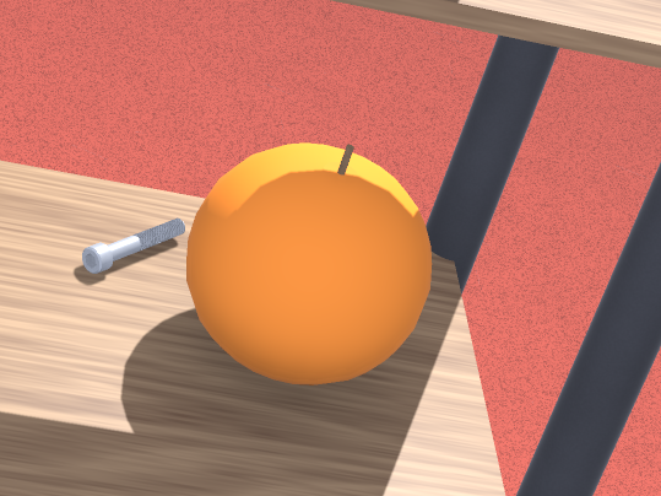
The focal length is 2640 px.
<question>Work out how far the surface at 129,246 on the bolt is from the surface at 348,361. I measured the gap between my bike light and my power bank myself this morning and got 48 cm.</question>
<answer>9.8 cm</answer>
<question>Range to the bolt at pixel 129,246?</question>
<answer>88.7 cm</answer>
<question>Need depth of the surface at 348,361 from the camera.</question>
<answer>83.4 cm</answer>
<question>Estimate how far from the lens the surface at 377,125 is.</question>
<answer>354.8 cm</answer>
